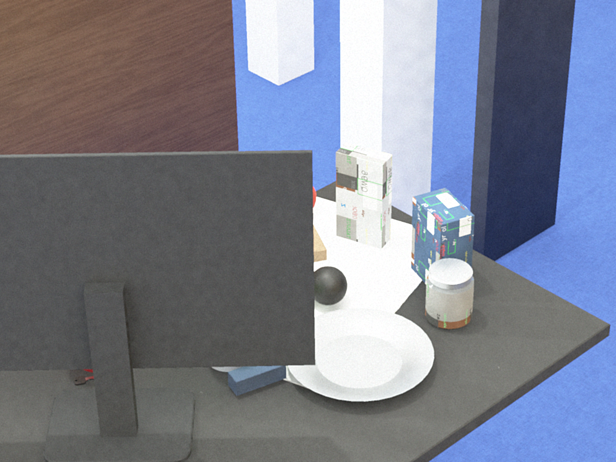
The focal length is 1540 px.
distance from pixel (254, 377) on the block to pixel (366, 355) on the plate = 0.6 ft
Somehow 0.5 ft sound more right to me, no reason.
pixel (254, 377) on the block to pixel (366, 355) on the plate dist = 0.6 ft
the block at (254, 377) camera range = 7.9 ft
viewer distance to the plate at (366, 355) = 8.2 ft
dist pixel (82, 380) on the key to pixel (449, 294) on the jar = 2 ft
